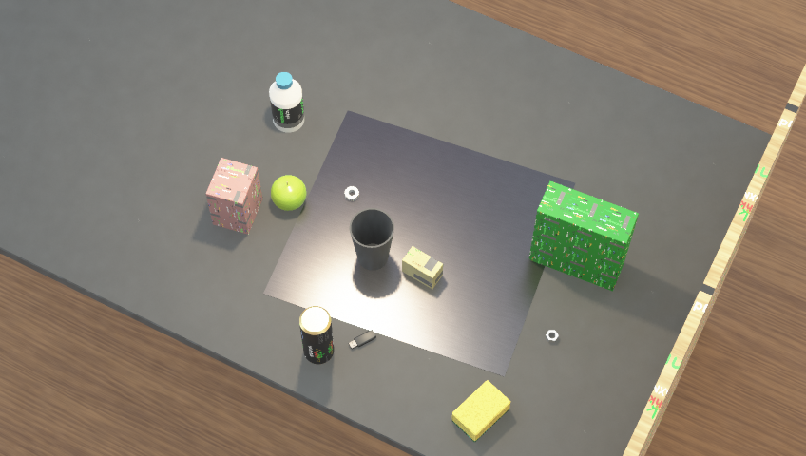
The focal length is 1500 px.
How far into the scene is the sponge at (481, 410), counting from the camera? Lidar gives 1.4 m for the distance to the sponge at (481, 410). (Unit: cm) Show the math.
Distance ~ 140.0 cm, as given
Answer: 140.0 cm
